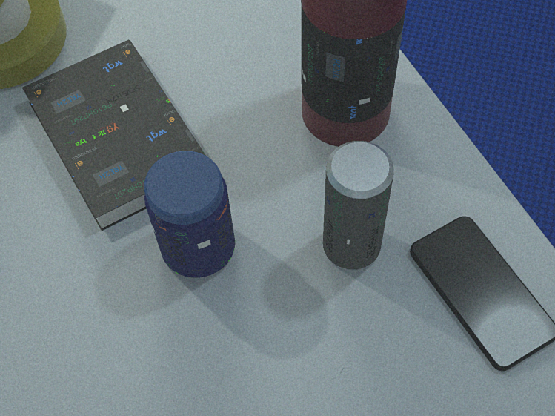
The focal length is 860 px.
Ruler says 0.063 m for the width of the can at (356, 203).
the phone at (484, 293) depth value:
0.948 m
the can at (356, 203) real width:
0.063 m
